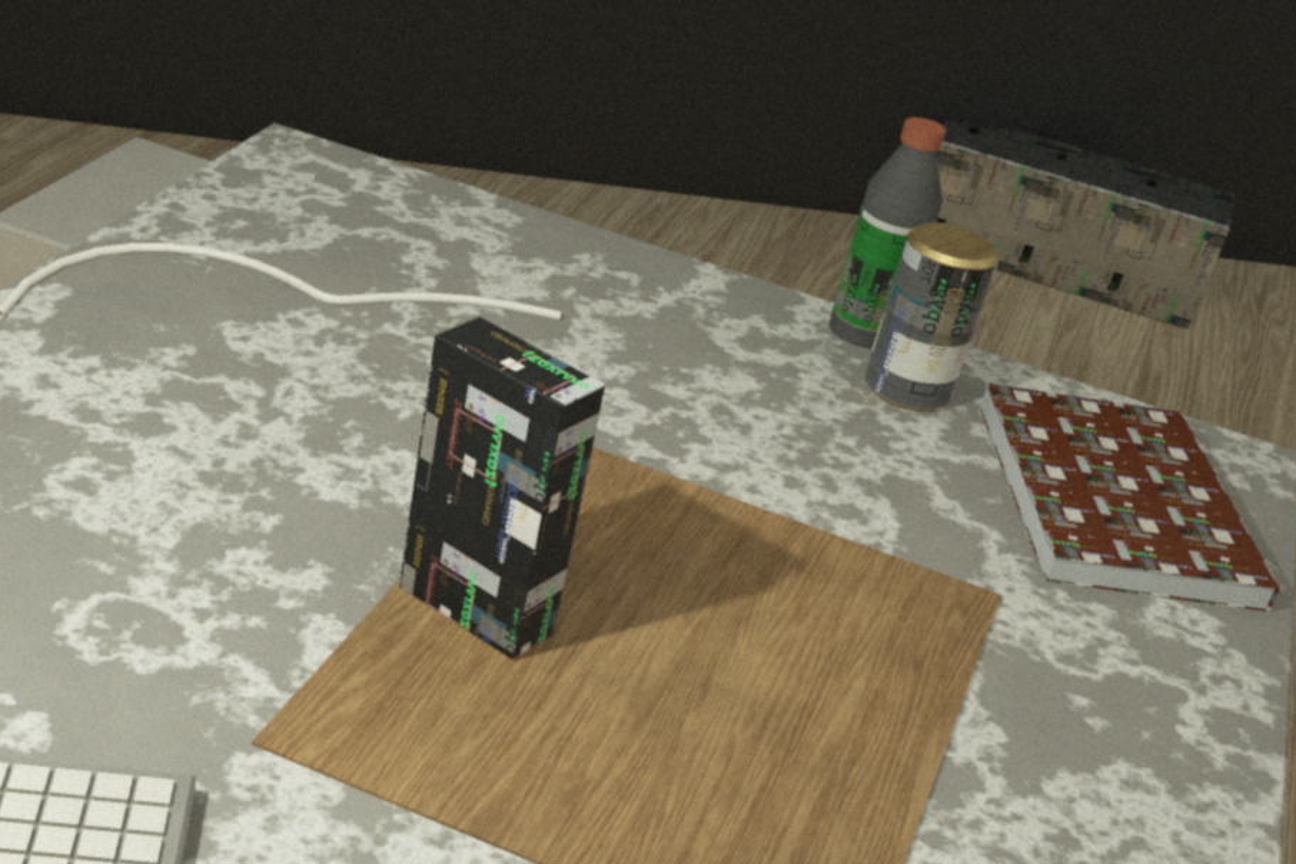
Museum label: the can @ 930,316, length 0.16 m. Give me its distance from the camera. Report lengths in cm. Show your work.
Real size ≈ 16.0 cm (from the question)
Endpoints: (899, 407), (959, 228)
Size in the image = √((959 - 899)² + (407 - 228)²) = 189 px
Focal length ≈ 1790 px
Distance from the camera = focal length × real size / size in the image = 1790 × 16.0 / 189 = 151.5 cm
